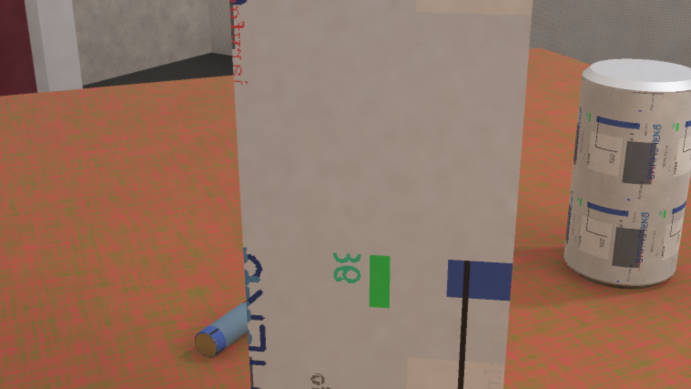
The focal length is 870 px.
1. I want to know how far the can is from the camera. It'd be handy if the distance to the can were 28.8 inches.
18.6 inches
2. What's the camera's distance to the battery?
16.9 inches
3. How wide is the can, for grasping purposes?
2.5 inches
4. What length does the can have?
5.2 inches
